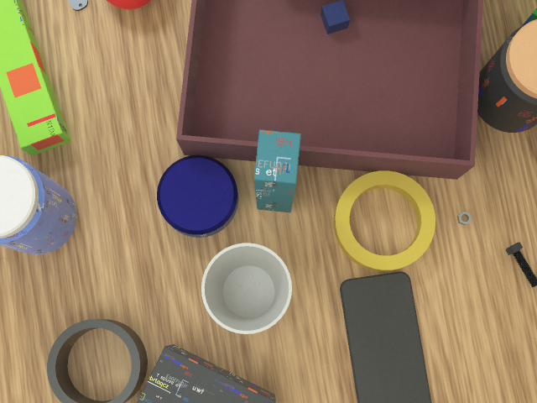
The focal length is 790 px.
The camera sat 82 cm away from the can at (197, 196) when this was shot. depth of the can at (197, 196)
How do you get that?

Depth = 82.0 cm, as given
Answer: 82.0 cm
